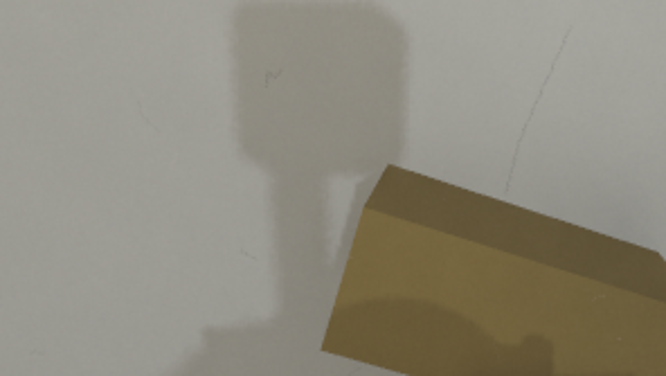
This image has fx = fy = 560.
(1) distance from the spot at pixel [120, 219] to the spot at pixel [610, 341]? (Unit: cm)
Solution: 14.1 centimetres
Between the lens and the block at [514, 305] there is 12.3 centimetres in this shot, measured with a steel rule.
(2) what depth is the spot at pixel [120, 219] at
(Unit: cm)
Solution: 18.5 centimetres
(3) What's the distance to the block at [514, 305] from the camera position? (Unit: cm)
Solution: 12.3 centimetres
